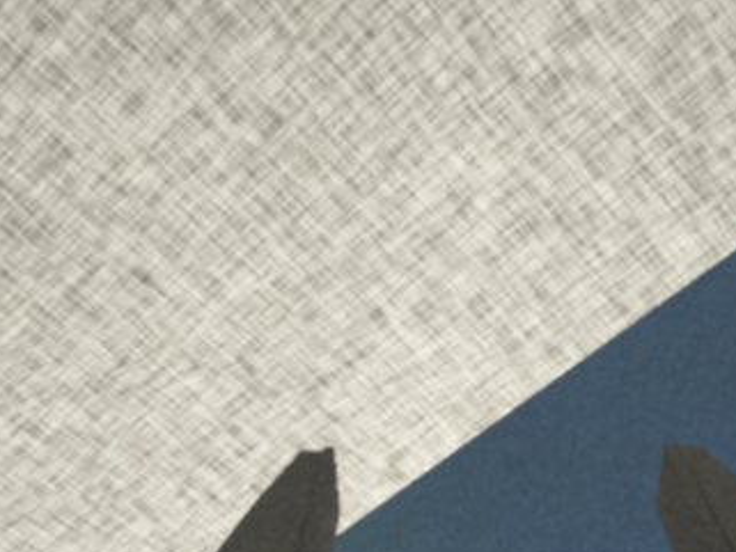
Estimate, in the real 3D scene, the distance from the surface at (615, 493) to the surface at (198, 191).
0.513 metres.
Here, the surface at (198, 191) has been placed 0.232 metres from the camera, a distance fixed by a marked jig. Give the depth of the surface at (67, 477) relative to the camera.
0.288 metres.
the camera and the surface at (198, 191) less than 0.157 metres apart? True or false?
False.
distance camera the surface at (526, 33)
0.2 metres.
